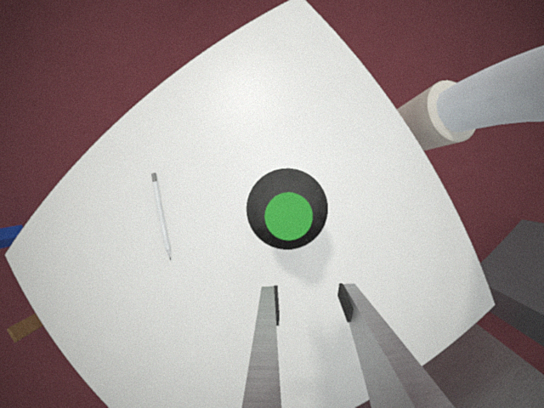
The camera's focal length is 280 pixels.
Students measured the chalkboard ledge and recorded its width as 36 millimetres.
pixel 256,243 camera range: 359 millimetres
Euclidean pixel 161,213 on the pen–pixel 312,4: 1436 millimetres
